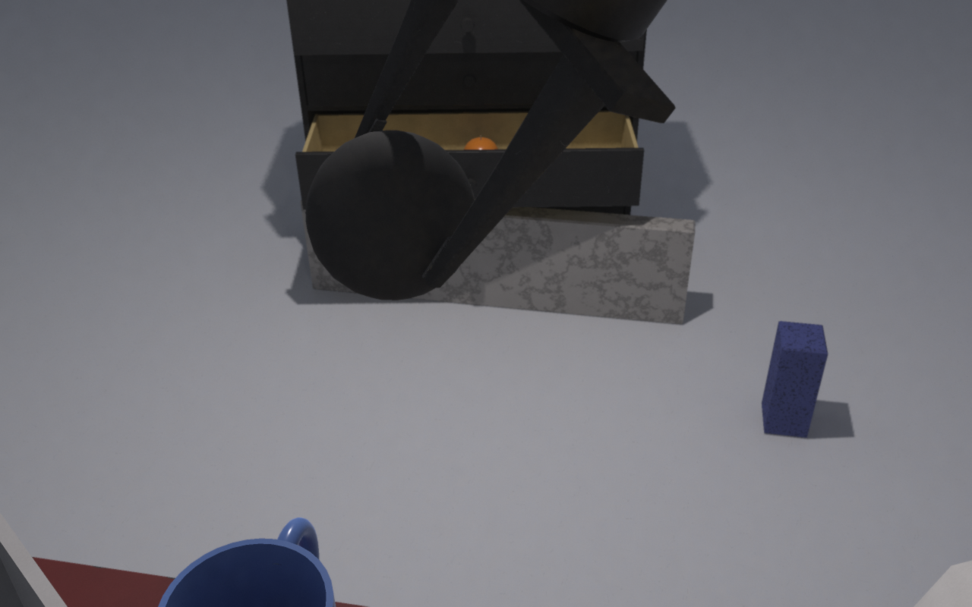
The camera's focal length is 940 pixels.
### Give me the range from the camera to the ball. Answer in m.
0.287 m.

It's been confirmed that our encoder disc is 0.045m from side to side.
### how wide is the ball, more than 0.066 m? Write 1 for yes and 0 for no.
0

